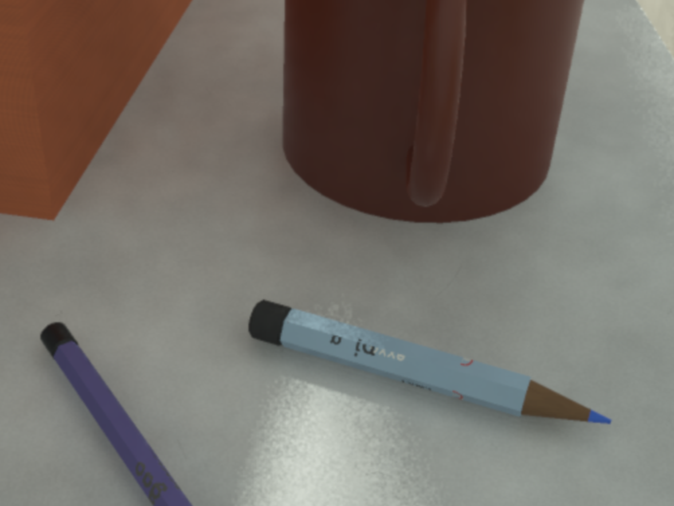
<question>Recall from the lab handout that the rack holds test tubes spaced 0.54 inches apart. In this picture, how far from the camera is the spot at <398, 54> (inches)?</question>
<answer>11.3</answer>
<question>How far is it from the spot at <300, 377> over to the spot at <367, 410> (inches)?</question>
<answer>0.8</answer>
